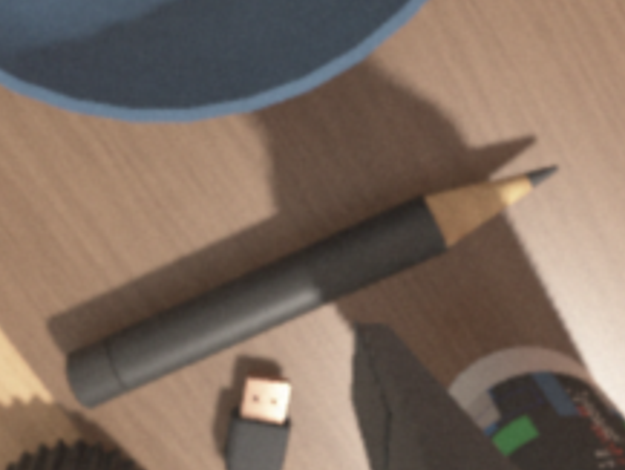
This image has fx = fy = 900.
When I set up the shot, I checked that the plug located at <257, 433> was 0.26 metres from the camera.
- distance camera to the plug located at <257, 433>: 0.26 metres
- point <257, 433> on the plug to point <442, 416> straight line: 0.16 metres
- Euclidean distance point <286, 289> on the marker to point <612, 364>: 0.1 metres
